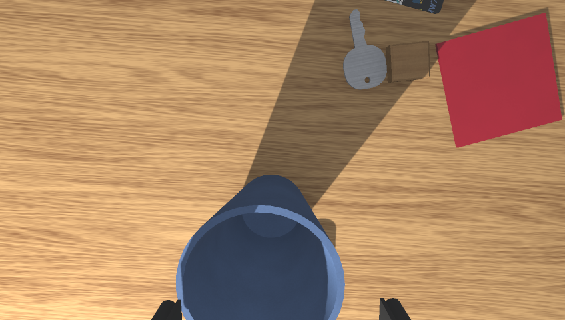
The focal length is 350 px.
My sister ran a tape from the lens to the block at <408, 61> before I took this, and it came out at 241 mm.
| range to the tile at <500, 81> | 253 mm. |
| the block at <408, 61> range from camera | 241 mm. |
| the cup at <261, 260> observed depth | 239 mm. |
